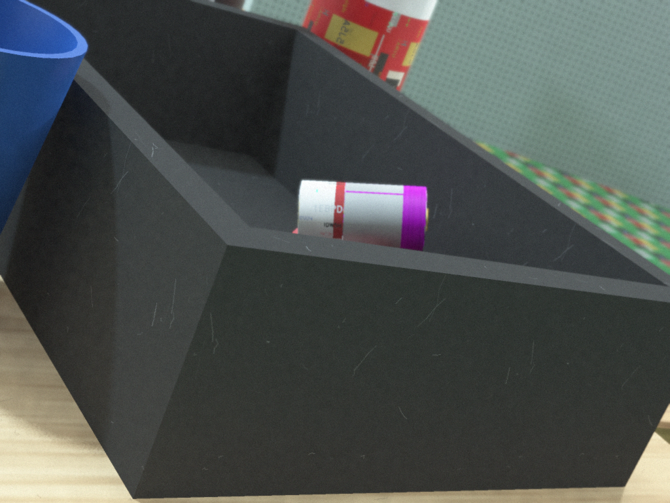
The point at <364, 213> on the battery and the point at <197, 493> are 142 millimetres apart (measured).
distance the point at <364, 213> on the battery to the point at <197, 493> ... 142 millimetres.
